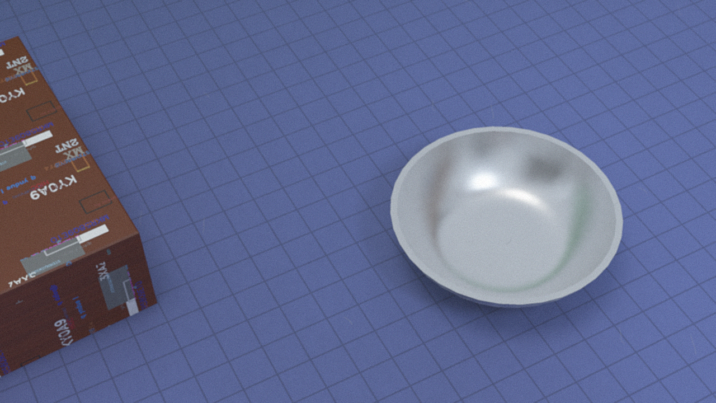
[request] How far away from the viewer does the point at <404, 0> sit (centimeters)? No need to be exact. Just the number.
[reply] 63
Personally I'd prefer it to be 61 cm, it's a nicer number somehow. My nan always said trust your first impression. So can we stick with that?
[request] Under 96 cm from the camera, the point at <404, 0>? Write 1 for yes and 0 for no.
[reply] 1
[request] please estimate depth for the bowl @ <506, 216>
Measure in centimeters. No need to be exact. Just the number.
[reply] 52
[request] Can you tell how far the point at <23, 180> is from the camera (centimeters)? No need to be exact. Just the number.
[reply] 47
